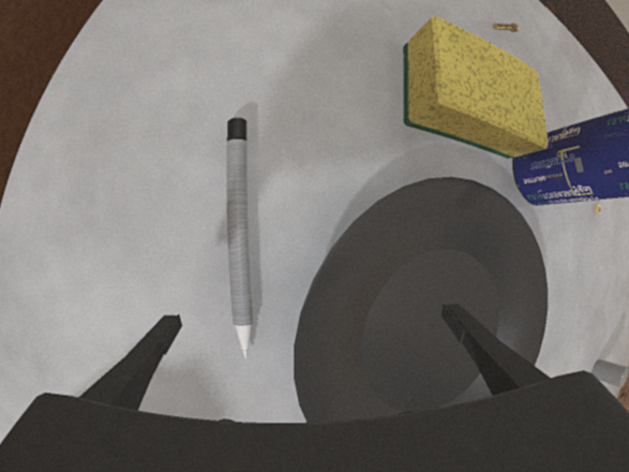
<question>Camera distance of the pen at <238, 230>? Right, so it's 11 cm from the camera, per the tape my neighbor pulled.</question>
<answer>11 cm</answer>
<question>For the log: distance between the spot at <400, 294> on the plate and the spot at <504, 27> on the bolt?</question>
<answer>About 19.1 cm</answer>
